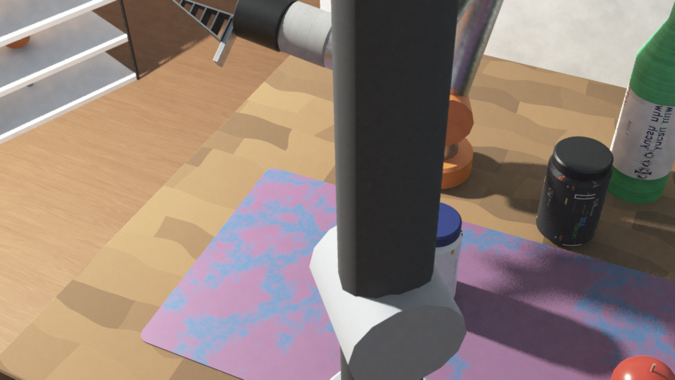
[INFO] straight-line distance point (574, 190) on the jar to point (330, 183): 31.2 centimeters
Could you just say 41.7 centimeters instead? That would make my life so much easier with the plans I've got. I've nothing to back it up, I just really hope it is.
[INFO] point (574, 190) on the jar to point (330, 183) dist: 31.2 centimeters
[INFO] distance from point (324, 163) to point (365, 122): 59 centimeters
